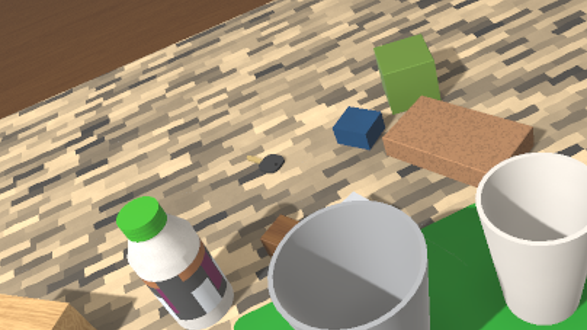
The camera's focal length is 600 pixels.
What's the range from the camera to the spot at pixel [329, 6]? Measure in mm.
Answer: 774 millimeters
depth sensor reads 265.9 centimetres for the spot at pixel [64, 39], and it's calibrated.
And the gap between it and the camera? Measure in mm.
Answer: 2659 millimeters
